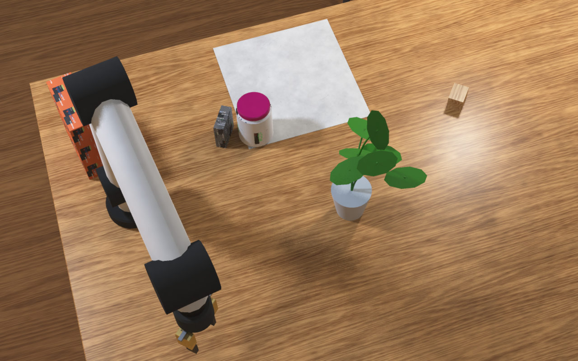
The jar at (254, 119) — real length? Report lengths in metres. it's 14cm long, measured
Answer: 0.14 metres end to end.
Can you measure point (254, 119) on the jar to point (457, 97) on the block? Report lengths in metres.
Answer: Straight line: 0.53 metres.
